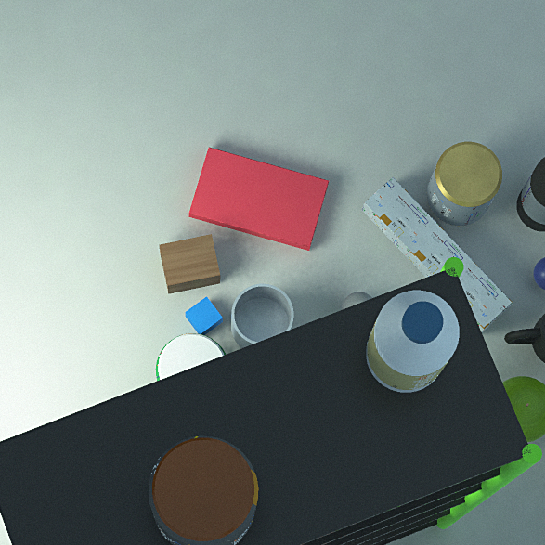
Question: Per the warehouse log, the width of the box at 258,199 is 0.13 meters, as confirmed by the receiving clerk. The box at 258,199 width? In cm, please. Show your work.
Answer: True size = 13.0 cm (from the question)
So the width is 13.0 cm.
